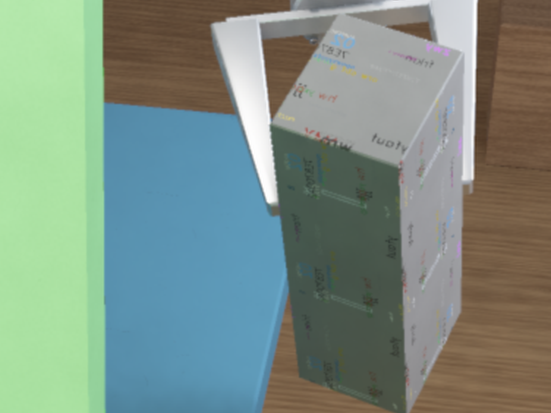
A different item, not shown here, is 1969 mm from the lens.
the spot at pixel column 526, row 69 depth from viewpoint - 2979 mm
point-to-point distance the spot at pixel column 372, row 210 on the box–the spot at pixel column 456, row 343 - 1783 mm
